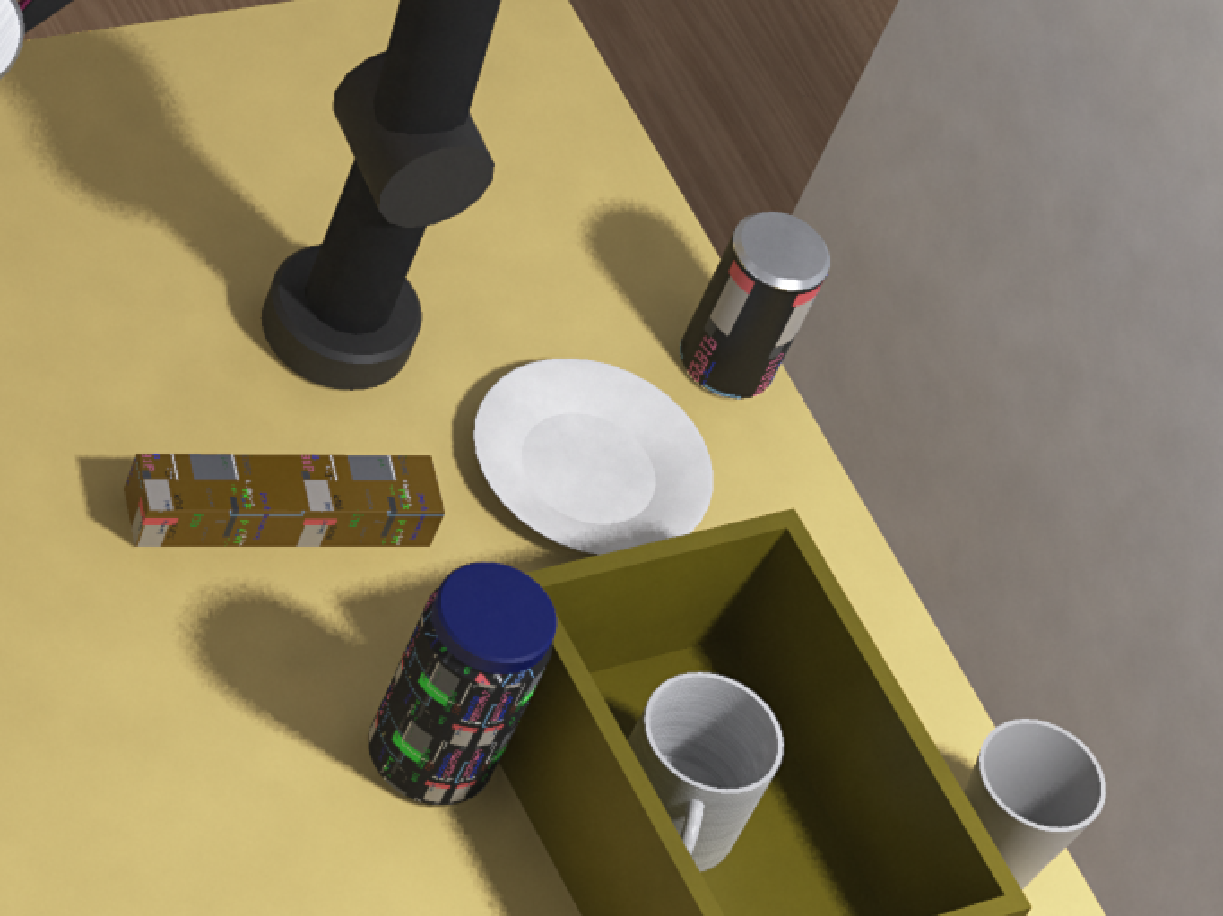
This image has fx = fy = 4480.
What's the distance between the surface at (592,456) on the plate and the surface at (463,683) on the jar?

Around 0.34 m.

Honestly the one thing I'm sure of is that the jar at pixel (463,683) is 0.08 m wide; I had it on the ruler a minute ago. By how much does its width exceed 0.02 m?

0.06 m.

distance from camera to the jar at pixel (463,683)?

Around 2.71 m.

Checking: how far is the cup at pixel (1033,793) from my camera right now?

Around 2.9 m.

